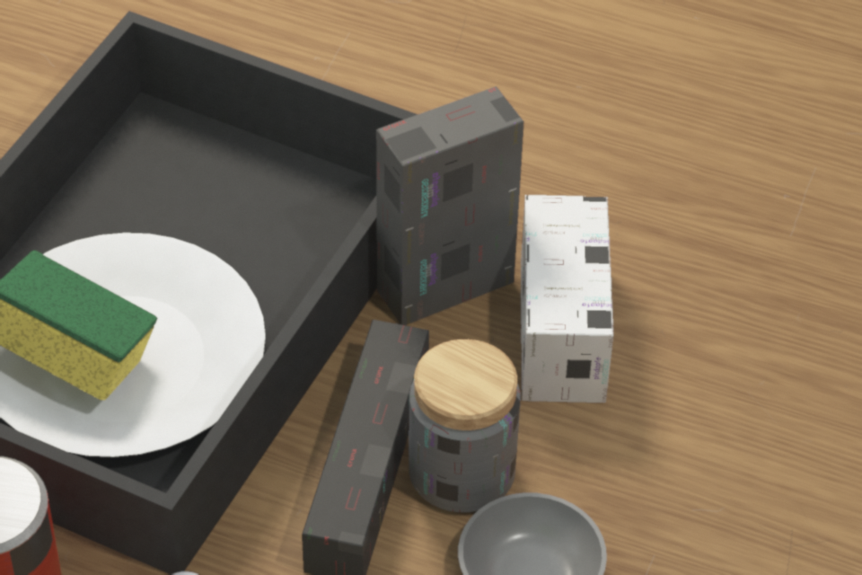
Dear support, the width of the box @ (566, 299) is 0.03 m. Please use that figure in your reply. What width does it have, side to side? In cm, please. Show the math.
Actual size = 3.0 cm (your figure)
No estimate is needed, so the answer is 3.0 cm.
